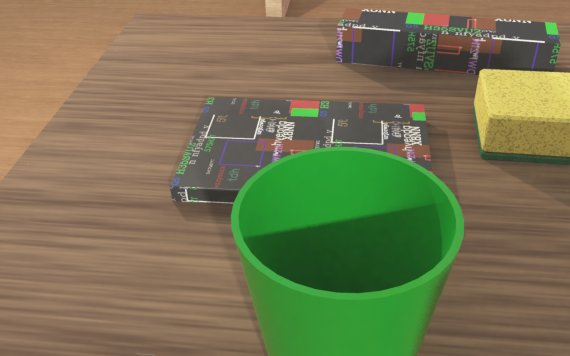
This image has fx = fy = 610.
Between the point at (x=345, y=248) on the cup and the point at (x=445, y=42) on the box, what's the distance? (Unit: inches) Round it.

12

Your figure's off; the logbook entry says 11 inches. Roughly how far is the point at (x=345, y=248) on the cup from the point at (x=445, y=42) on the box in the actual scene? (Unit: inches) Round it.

11

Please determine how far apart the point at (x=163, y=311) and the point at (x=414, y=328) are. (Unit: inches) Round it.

6

